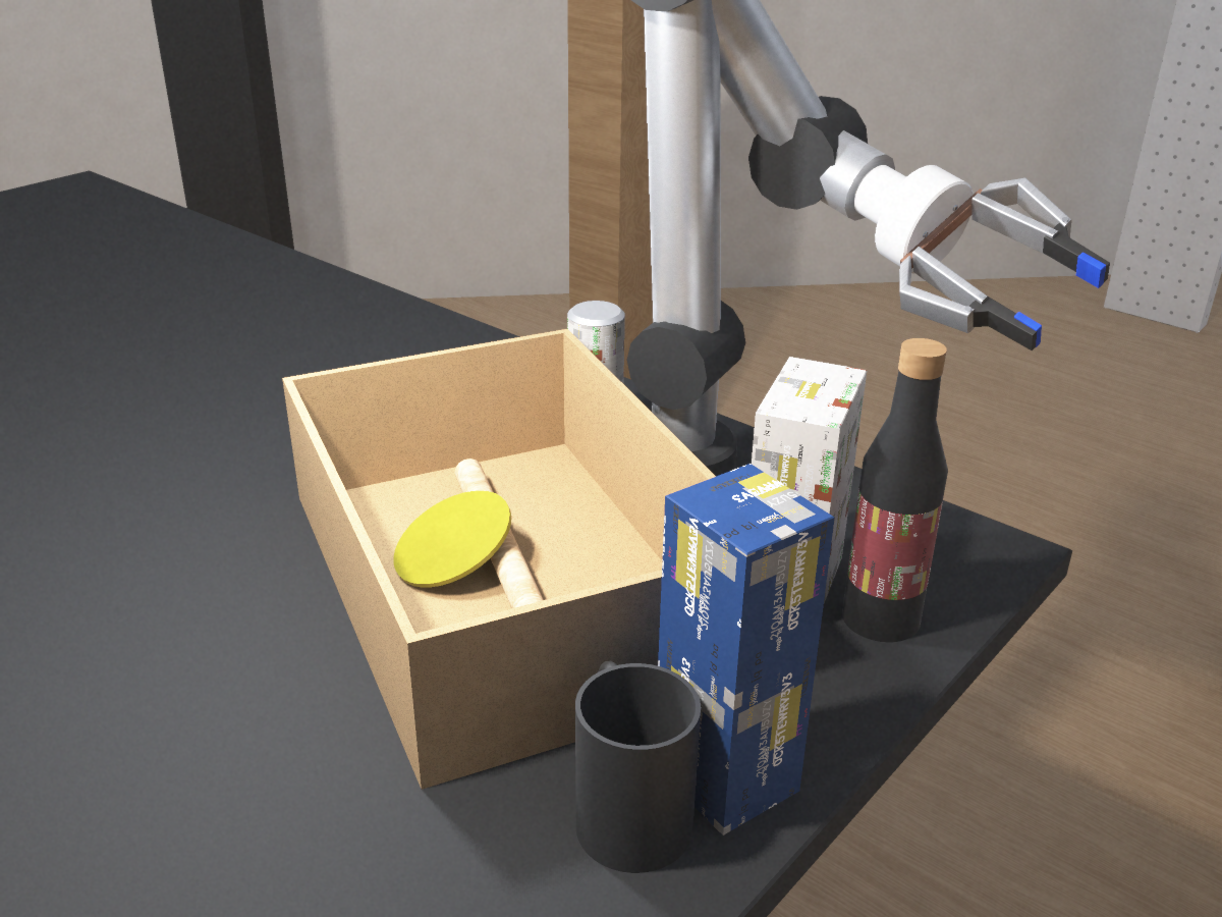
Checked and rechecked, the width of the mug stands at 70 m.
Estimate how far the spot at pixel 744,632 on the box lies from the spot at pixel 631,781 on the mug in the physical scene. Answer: 108mm.
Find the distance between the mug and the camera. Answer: 674mm.
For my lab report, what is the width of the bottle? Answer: 58mm.
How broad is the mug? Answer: 70 m can't be right. It looks like about 70mm.
